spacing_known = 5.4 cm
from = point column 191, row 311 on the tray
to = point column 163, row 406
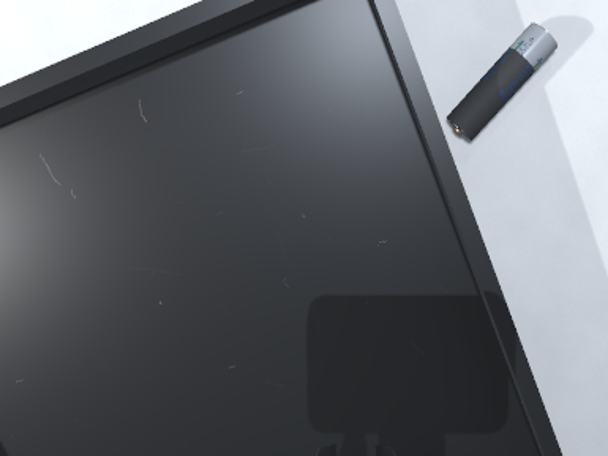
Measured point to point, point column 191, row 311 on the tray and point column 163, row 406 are 5.4 cm apart.
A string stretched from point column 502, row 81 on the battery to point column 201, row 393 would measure 21.3 cm.
